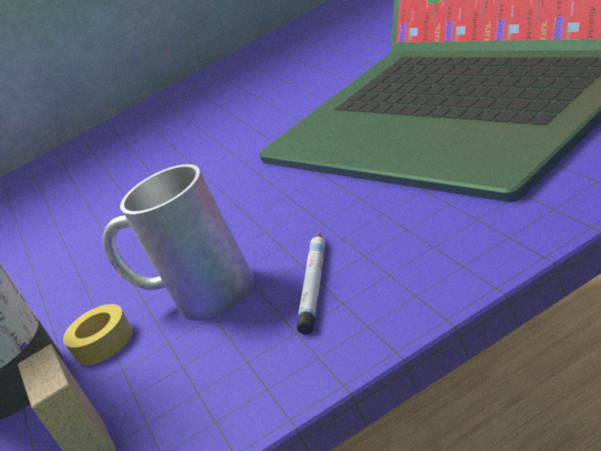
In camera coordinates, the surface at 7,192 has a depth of 1151 mm.
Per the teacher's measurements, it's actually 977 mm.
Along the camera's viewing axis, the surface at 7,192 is 977 mm out.
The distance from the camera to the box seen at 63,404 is 468 mm.
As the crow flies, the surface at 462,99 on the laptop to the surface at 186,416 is 340 mm.
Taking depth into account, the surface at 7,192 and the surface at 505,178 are 608 mm apart.
